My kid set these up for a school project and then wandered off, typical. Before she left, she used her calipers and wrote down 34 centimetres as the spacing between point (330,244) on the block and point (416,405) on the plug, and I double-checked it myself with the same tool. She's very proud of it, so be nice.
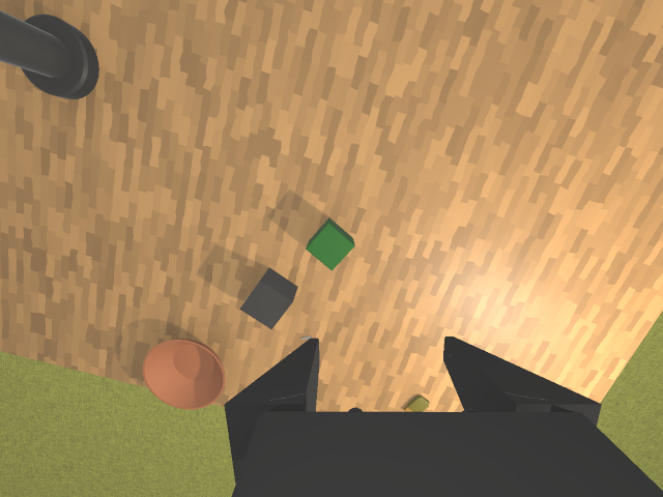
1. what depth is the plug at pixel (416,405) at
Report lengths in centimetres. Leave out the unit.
49.7
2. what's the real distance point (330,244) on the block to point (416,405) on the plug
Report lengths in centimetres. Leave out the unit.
34
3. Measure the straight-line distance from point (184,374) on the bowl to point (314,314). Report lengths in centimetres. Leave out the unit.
25.6
